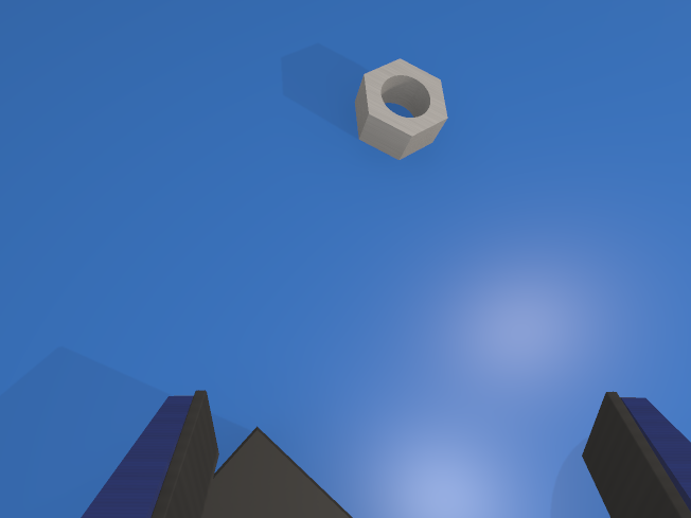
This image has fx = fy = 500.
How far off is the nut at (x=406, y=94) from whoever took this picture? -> roughly 25.3cm
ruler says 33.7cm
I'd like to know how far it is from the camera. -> 33.7cm
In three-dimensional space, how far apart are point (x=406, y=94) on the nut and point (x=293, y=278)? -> roughly 14.8cm
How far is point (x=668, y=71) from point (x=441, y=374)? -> roughly 33.3cm
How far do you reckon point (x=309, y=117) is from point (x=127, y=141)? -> roughly 11.2cm
